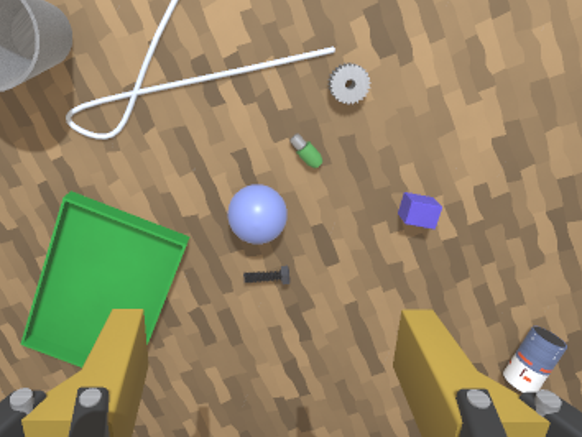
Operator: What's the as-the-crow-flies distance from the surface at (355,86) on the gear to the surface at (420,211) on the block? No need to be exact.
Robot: 0.13 metres.
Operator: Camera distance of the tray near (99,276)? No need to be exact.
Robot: 0.49 metres.
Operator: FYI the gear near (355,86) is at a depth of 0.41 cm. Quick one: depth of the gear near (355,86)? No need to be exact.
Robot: About 0.41 metres, going by the photo. Is 0.41 cm a typo?
